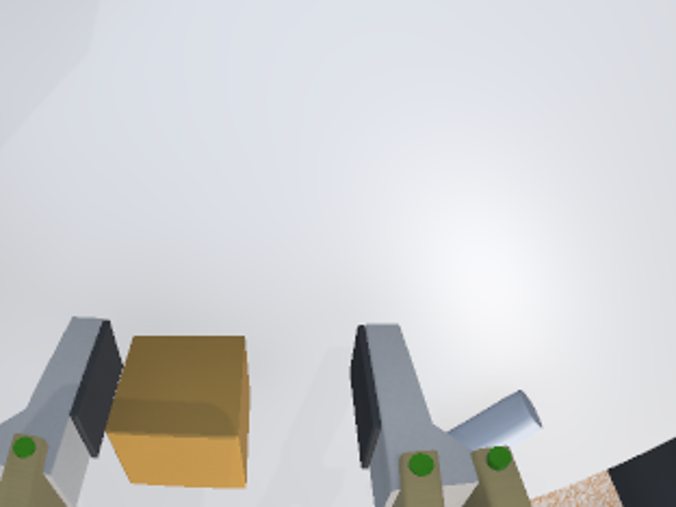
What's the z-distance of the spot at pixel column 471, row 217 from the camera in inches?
4.4 in
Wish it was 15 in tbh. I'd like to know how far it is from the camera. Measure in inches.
4.4 in
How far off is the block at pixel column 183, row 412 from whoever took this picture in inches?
4 in
